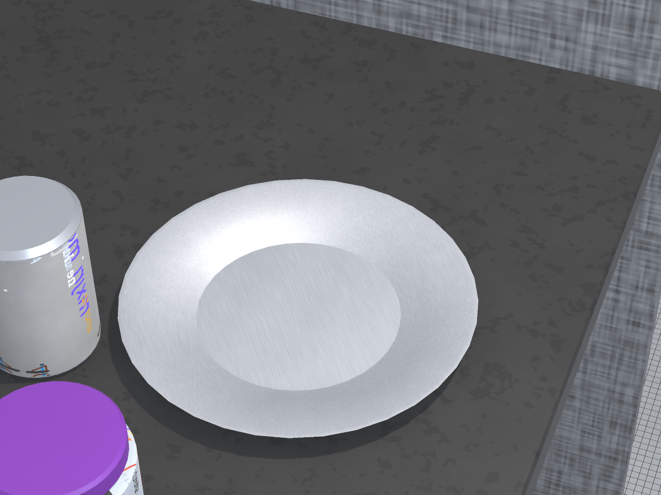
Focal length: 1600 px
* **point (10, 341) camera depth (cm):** 97.7
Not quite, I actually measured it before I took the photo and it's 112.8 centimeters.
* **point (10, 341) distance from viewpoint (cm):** 112.8
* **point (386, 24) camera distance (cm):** 153.5
